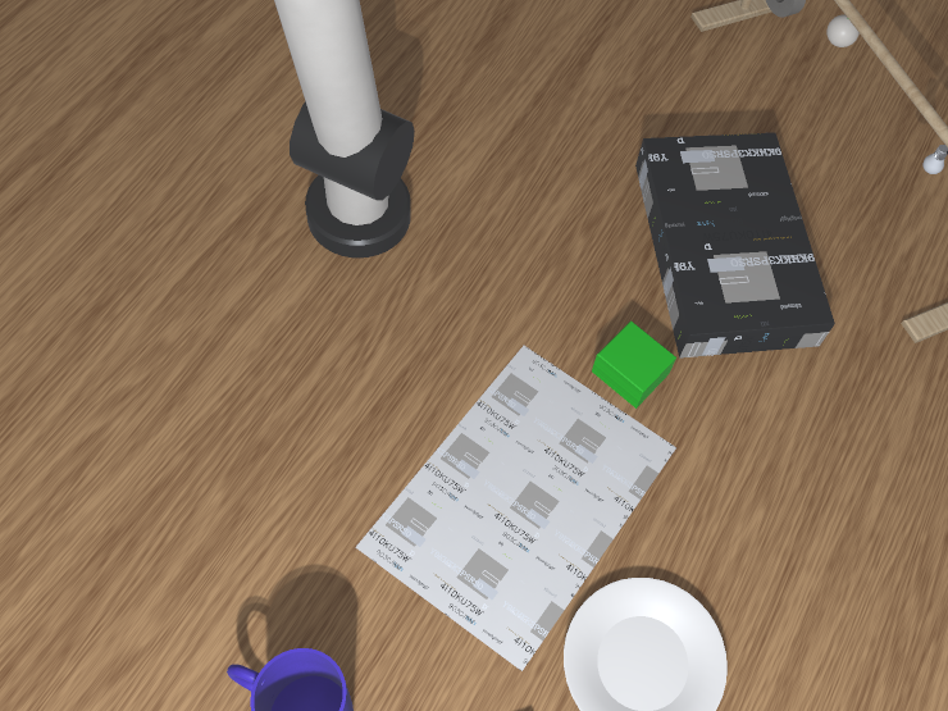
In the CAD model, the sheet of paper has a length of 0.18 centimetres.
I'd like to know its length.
I think there's been a mix-up: it looks like 29.3 centimetres, not 0.18 centimetres.
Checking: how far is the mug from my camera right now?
~99.3 centimetres.
